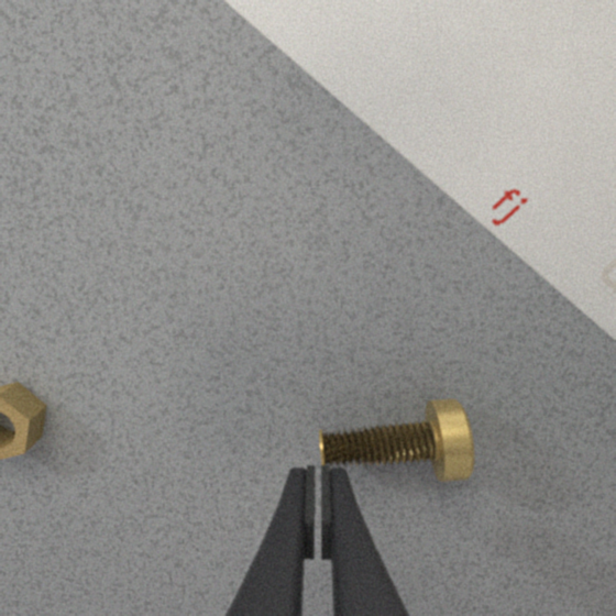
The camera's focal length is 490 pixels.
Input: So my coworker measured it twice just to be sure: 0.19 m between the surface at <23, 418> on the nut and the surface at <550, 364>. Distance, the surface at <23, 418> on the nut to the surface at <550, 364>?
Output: 0.19 m
